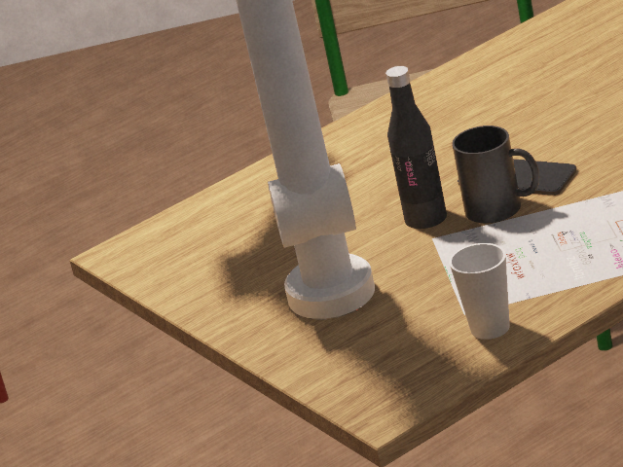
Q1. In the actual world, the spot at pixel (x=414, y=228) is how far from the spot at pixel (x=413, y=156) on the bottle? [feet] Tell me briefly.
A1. Just about 0.4ft.

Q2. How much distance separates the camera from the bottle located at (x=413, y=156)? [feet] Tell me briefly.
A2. Depth: 10.2ft.

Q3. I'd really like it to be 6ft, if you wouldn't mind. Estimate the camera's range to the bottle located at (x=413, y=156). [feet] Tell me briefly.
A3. Estimated at 10.2ft.

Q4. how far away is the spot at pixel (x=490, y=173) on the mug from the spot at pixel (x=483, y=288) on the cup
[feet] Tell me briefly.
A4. 1ft

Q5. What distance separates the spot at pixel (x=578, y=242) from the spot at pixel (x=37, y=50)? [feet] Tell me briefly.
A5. Just about 10.4ft.

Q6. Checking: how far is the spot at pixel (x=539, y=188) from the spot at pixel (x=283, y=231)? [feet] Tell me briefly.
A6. Around 1.4ft.

